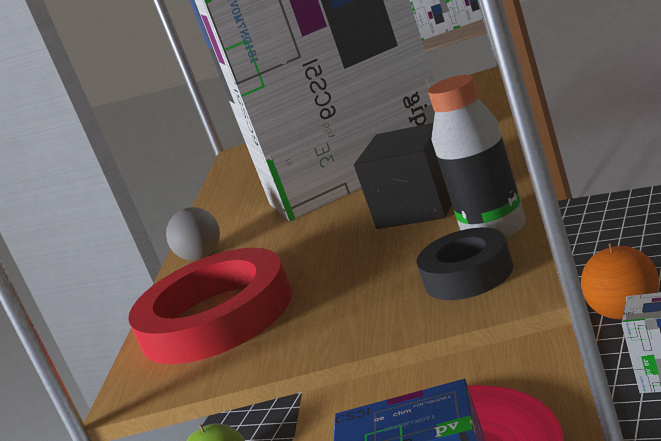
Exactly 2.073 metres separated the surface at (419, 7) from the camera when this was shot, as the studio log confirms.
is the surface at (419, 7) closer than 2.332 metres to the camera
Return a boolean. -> true
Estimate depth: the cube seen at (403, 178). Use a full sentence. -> The distance between the lens and the cube seen at (403, 178) is 0.613 metres.
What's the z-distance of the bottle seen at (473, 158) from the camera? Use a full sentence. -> The camera depth at the bottle seen at (473, 158) is 0.547 metres.
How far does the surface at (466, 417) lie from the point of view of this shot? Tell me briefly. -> The surface at (466, 417) sits 0.59 metres from the camera.
